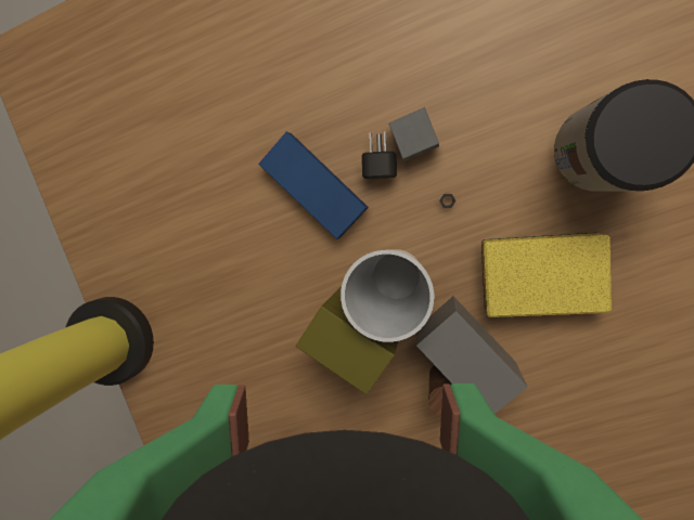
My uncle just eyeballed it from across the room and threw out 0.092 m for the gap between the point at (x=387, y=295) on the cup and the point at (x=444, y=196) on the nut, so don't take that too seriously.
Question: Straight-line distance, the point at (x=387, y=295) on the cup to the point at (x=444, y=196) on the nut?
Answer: 0.105 m

